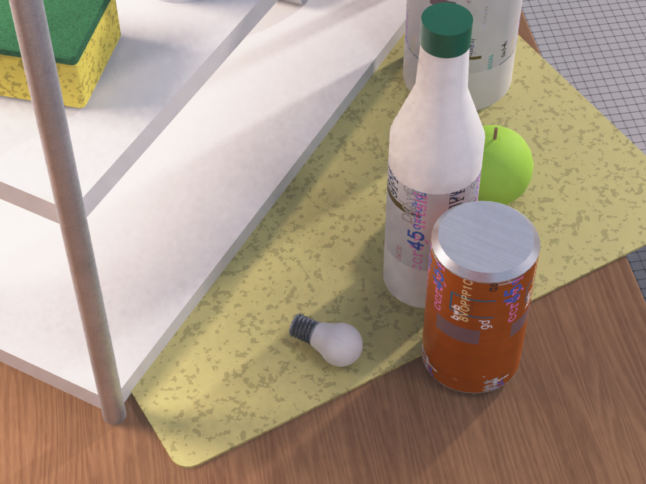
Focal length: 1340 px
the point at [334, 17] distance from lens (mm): 1114
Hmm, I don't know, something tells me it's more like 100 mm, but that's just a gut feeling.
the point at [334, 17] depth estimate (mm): 1114
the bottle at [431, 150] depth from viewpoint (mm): 819
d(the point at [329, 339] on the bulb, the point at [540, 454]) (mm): 154
